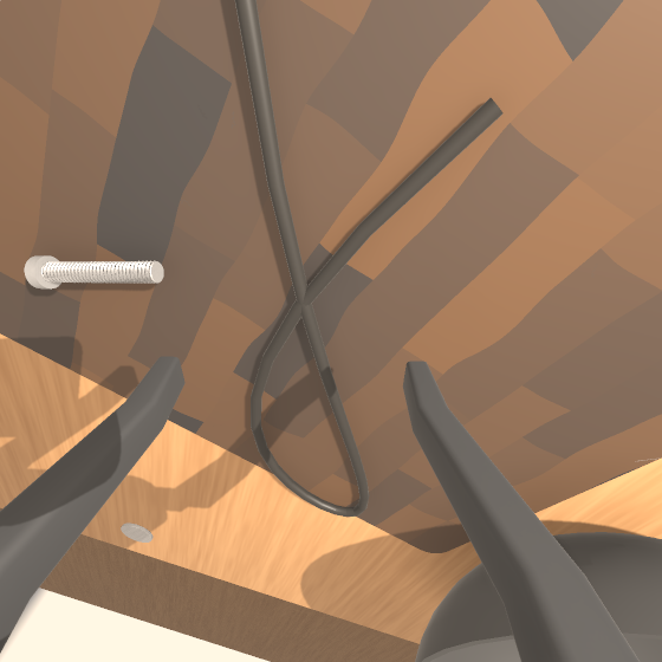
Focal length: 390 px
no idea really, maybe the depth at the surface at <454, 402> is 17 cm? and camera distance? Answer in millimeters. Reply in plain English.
I'd estimate 159 millimeters.

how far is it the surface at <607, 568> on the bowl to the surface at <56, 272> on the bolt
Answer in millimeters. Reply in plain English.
229 millimeters

